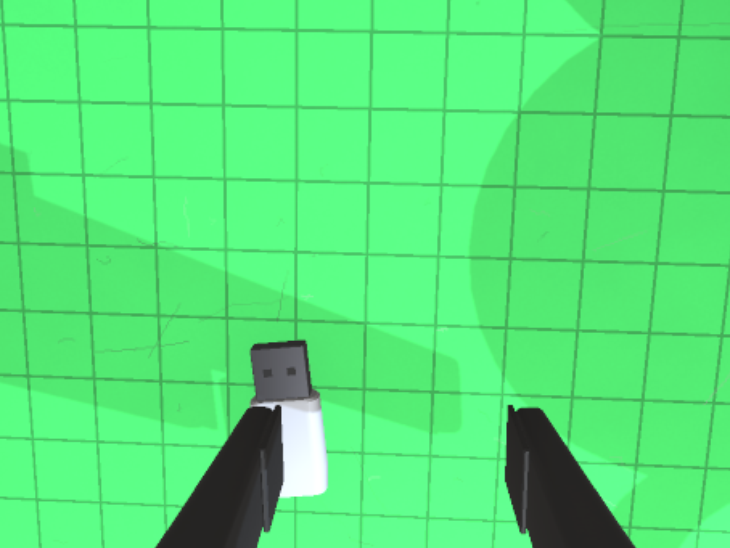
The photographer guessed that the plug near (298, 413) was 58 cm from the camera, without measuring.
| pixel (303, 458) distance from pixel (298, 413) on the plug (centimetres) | 1.1 |
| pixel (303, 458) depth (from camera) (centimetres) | 16 |
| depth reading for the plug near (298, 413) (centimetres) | 15.8 |
